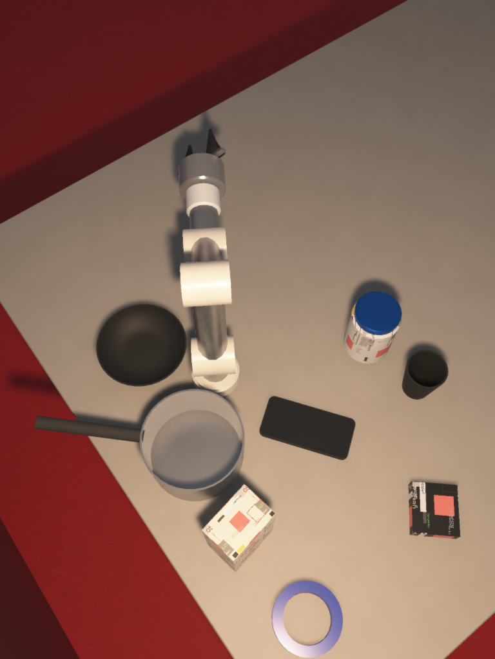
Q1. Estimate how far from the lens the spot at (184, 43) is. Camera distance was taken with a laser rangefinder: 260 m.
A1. It looks closer to 264 centimetres, so I'd double-check that 260 m.

